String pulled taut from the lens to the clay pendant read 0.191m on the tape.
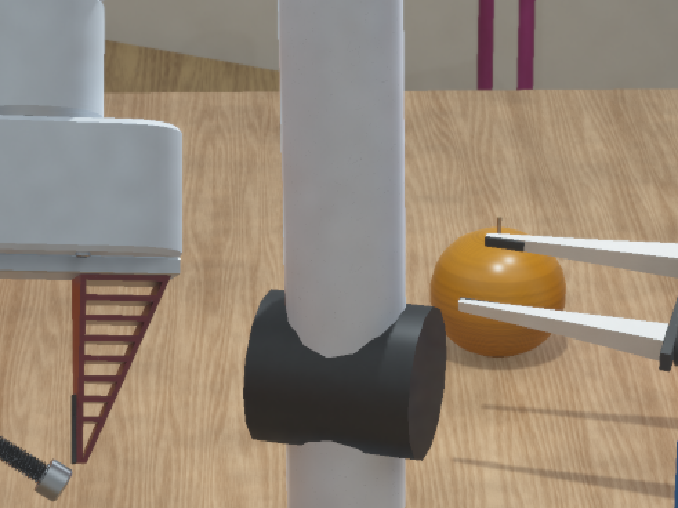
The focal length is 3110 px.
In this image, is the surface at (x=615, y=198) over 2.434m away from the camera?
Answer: No.
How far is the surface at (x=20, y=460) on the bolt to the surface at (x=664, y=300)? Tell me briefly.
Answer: Around 0.921m.
